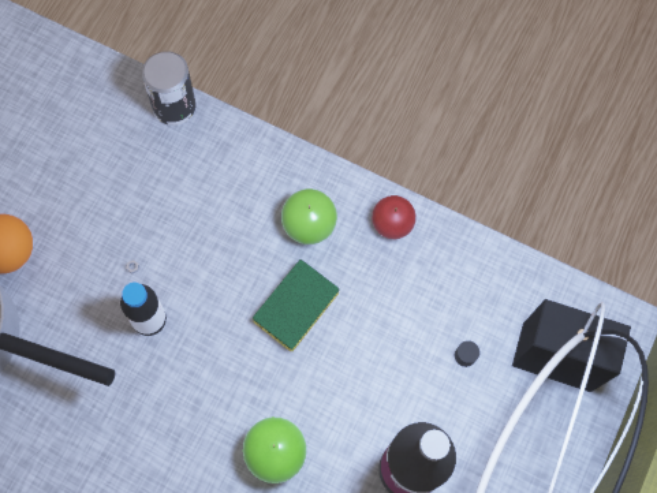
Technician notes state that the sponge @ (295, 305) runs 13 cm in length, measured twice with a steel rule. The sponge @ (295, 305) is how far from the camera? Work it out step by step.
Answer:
True size = 13.0 cm (your figure)
Edge pixels: (272, 335), (320, 274)
Size in pixels = √((320 - 272)² + (335 - 274)²) = 78 px
Focal length ≈ 1030 px
Depth = focal length · true size / size in pixels = 1030 · 13.0 / 78 = 171.7 cm
